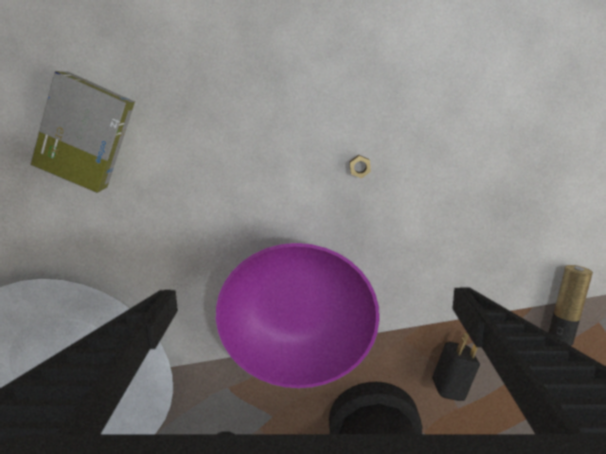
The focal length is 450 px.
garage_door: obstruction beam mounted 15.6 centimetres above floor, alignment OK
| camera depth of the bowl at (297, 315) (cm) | 41.1 |
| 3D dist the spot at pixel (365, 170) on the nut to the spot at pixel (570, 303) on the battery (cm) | 21.2 |
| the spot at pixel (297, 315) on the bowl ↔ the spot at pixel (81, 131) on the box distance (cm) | 23.5 |
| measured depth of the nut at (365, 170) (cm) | 36.6 |
